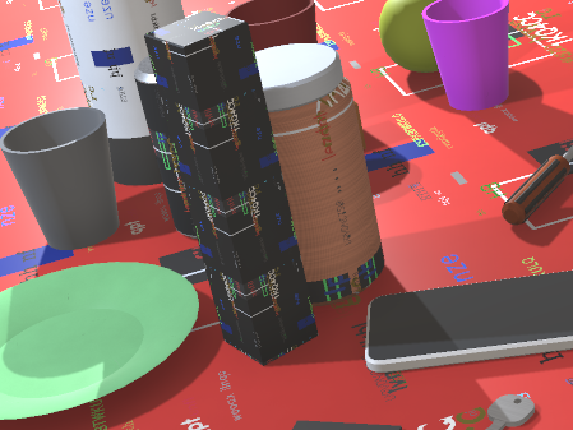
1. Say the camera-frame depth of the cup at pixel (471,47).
Maybe 0.977 meters.
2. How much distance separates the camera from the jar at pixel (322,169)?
The jar at pixel (322,169) sits about 0.749 meters away.
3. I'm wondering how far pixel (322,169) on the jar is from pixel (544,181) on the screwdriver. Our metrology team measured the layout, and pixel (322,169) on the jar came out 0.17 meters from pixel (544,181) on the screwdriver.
It's 0.17 meters.
